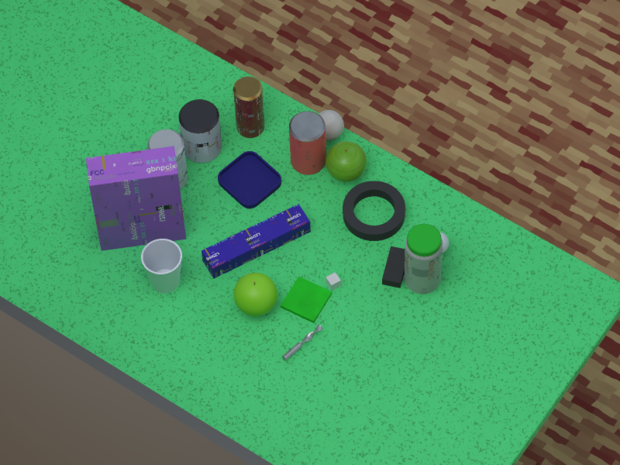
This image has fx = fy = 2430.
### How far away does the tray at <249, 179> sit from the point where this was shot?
4.47m.

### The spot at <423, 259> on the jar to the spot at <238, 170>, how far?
0.44m.

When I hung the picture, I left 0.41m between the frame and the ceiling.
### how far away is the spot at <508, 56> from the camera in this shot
5.49m.

